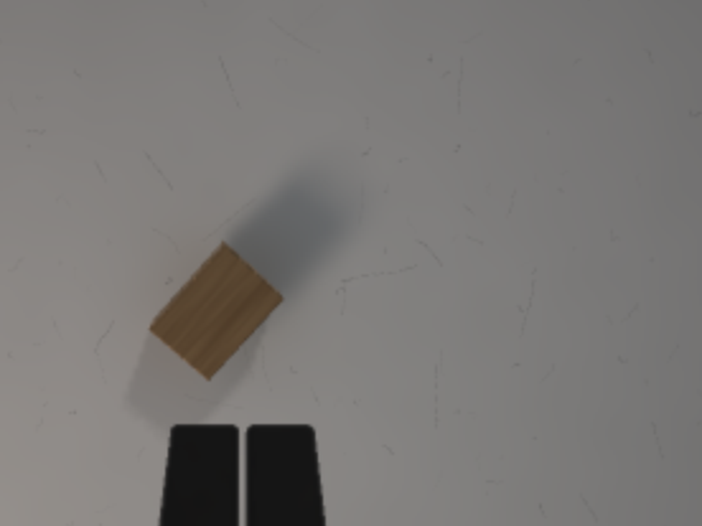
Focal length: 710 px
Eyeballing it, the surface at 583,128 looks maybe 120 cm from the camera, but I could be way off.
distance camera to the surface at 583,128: 22 cm
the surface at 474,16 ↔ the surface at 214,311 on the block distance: 10.7 cm
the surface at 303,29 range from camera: 20.2 cm
